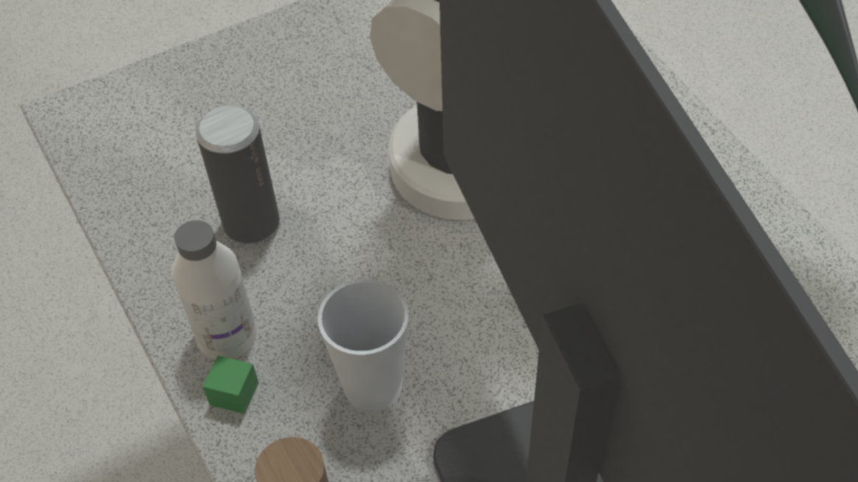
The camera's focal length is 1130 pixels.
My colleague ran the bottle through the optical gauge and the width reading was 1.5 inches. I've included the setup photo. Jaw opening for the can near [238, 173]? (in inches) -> Approximately 1.5 inches
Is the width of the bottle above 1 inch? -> Yes
